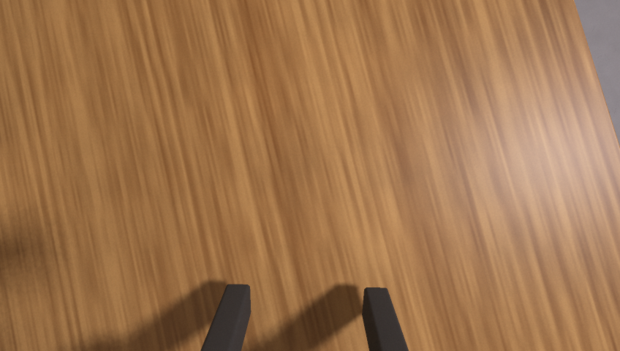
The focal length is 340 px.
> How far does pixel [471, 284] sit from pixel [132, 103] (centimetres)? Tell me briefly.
Straight line: 20.3 cm.
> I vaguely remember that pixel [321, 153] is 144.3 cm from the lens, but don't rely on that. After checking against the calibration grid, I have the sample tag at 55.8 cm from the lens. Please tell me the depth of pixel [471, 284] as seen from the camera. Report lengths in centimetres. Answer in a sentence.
The camera is 16.9 cm from pixel [471, 284].
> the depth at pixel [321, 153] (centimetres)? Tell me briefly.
17.7 cm, roughly.
